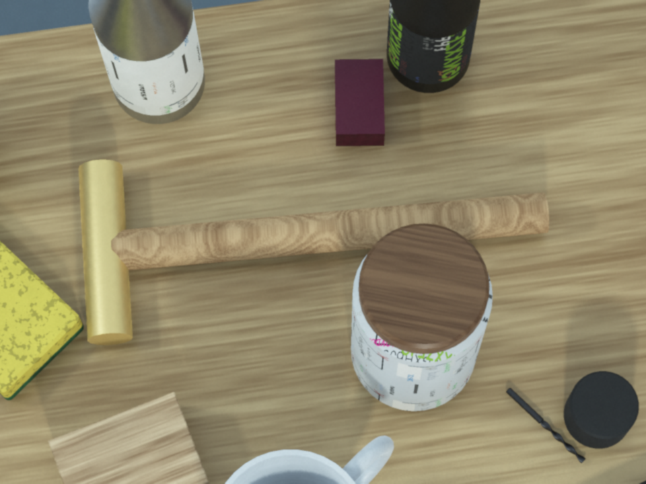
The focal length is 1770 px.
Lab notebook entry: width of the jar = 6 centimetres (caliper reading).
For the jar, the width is 6 centimetres.
